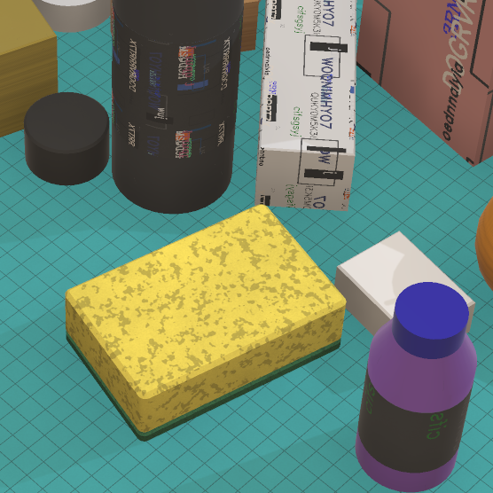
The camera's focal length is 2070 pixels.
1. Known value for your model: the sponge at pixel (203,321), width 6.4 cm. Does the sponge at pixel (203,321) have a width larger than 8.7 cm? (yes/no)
no
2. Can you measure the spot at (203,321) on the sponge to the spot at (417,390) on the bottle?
about 9.5 cm
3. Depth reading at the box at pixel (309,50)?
about 86.6 cm
